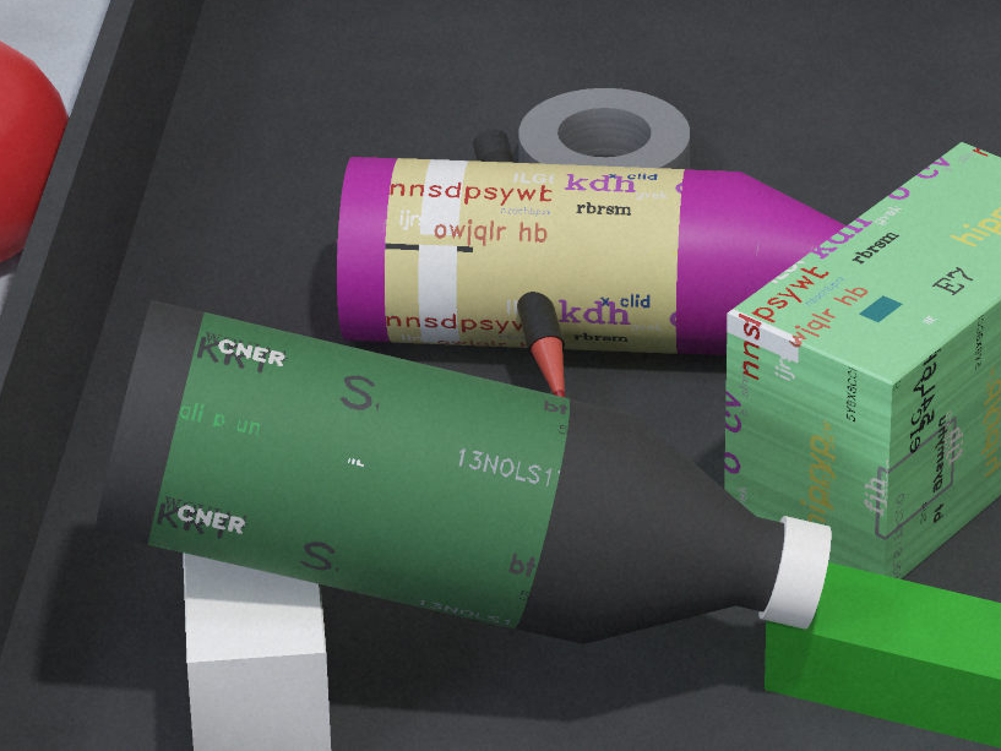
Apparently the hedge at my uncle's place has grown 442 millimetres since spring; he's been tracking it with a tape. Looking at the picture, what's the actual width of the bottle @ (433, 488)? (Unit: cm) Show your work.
Depth ≈ 114.4 cm
Endpoints: (445, 612), (499, 383)
Apparent span = sqrt((499 - 445)^2 + (612 - 383)^2) = 235 px
Focal length ≈ 4120 px
True span = depth * apparent span / focal length = 114.4 * 235 / 4120 = 6.5 cm
